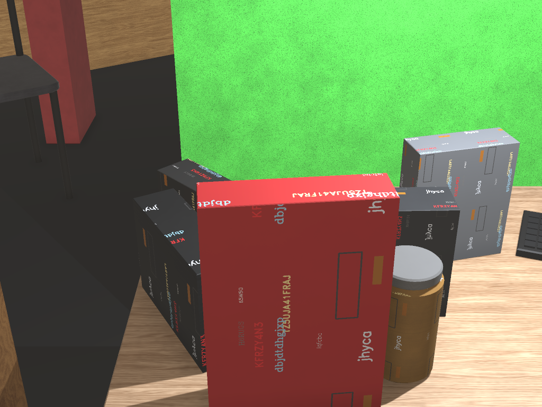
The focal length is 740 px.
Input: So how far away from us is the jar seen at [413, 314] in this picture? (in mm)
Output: ~836 mm
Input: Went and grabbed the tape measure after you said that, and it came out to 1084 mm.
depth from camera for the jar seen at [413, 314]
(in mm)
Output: 1084 mm
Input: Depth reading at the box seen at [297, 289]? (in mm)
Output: ~990 mm
